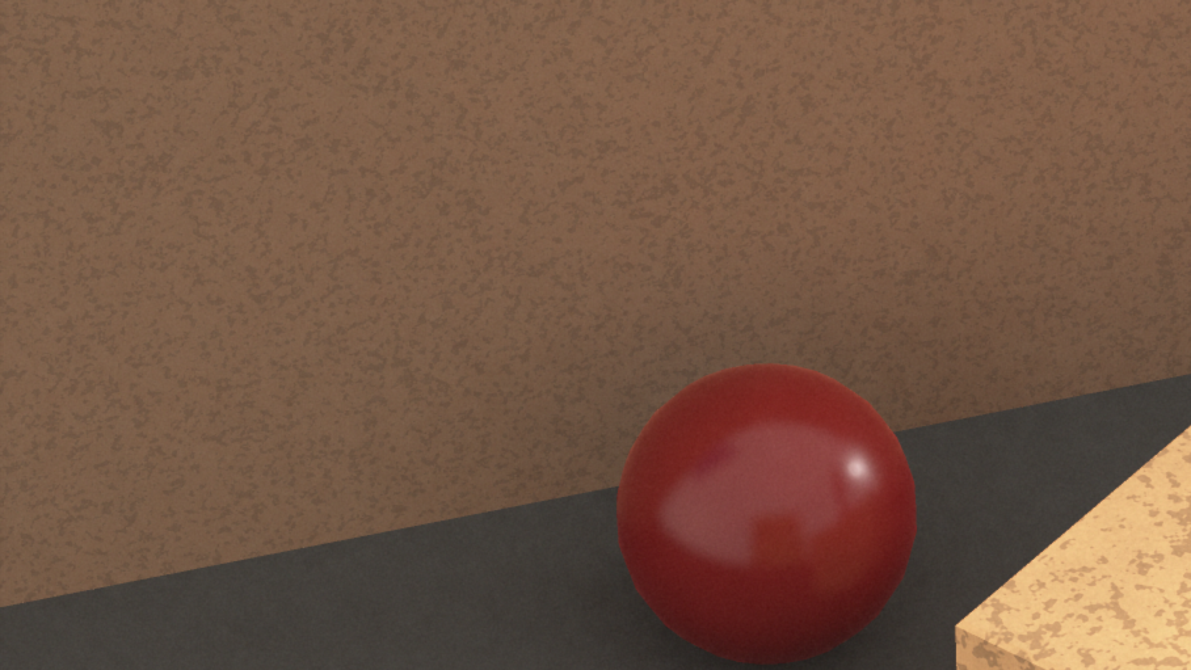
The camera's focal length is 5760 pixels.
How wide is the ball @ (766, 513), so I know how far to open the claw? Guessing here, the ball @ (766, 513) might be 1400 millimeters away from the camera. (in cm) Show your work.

Depth ≈ 81.1 cm
Opposite edges: (641, 430), (890, 596)
Span in the image = √((890 - 641)² + (596 - 430)²) = 299 px
Real span = depth · span in the image / focal length = 81.1 · 299 / 5760 = 4.2 cm
